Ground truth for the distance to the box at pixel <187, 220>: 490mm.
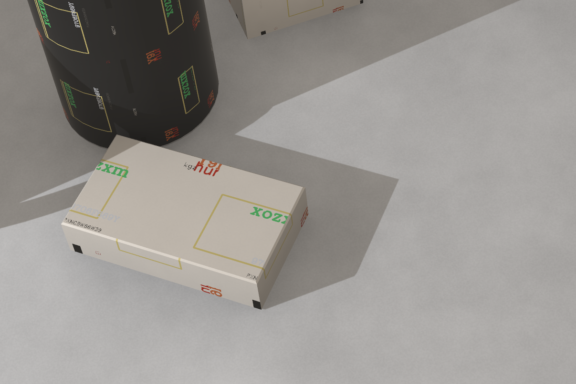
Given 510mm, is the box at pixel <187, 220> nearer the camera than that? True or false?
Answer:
true
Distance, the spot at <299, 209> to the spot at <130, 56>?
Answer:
I get 86mm.
